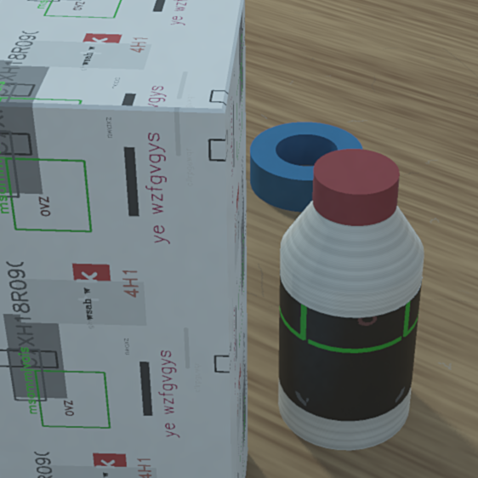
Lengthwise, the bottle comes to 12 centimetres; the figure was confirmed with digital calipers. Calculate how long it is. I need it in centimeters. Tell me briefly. 12 centimetres end to end.
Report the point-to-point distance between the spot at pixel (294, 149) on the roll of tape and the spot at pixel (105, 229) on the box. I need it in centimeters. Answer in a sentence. I get 32.5 centimetres.
